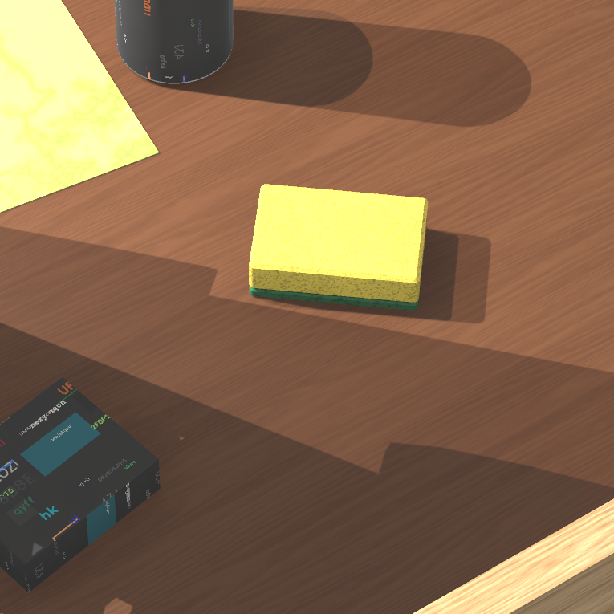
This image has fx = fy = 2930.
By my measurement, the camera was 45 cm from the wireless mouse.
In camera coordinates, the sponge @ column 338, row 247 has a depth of 154.1 cm.
